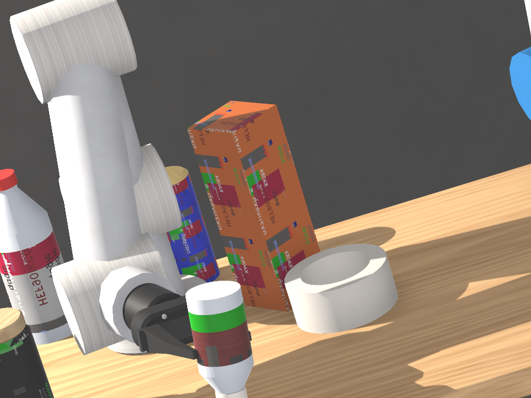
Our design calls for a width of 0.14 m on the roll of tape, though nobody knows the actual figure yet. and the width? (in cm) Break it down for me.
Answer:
Depth: about 336.7 cm
Edges: (291, 303), (391, 273)
Span in the image = sqrt((391 - 291)^2 + (303 - 273)^2) = 104 px
Focal length: about 3220 px
Actual span = depth * span in the image / focal length = 336.7 * 104 / 3220 = 10.9 cm
